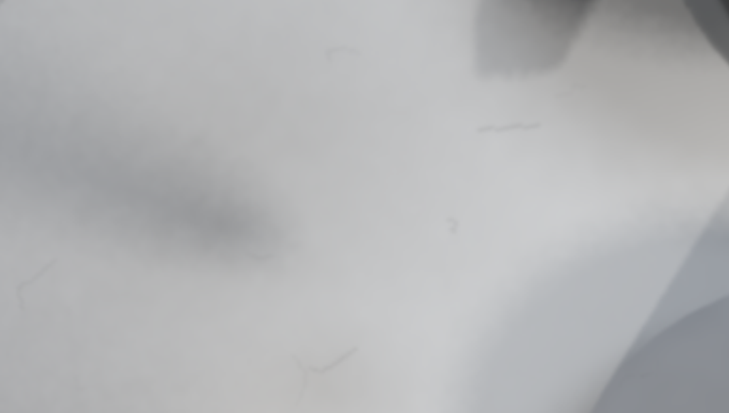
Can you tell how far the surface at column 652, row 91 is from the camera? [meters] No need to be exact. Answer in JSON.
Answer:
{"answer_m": 0.11}
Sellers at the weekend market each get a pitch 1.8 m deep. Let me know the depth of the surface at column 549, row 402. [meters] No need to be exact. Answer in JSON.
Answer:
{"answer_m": 0.14}
